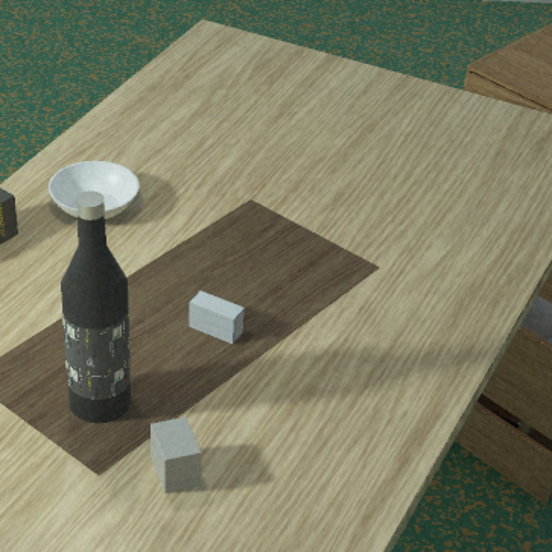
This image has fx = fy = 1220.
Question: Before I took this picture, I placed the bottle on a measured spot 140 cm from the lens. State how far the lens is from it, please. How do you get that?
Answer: Depth ≈ 140.0 cm (from the question)
So the depth is 140.0 cm.
